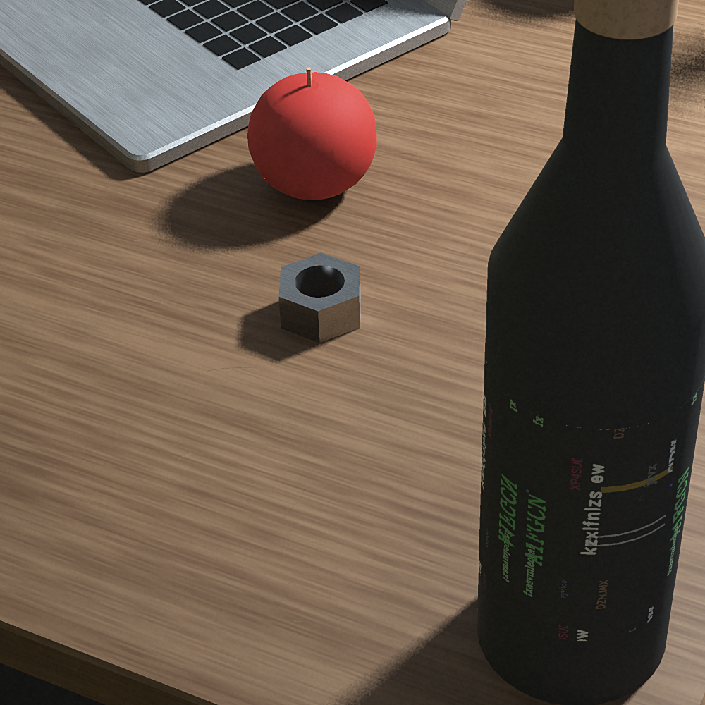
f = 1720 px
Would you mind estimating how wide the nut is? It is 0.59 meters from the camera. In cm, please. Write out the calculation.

Depth ≈ 59.0 cm (as stated)
Edges: (278, 297), (360, 297)
Size in pixels = 360 - 278 = 82 px
True size = depth × size in pixels / focal length = 59.0 × 82 / 1720 = 2.8 cm
